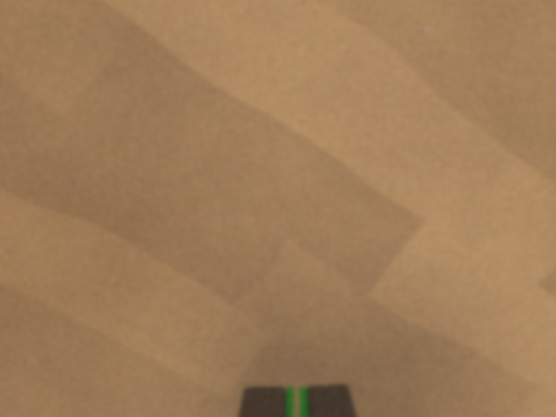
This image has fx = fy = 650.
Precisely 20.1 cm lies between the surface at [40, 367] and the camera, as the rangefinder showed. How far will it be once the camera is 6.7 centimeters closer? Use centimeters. 13.4 centimeters
